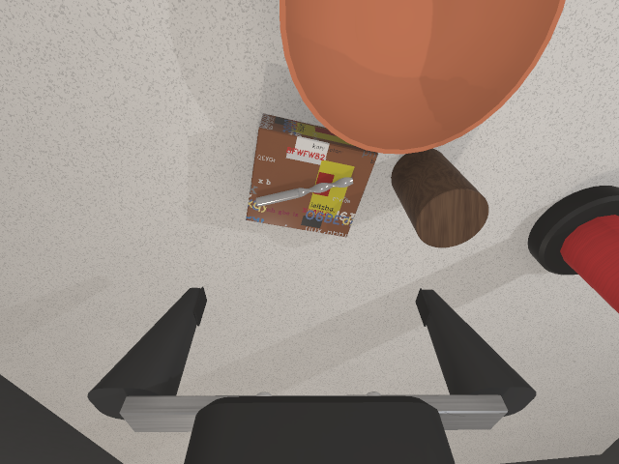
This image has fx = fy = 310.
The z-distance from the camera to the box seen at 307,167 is 8 inches.
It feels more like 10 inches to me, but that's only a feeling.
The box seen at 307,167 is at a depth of 8 inches.
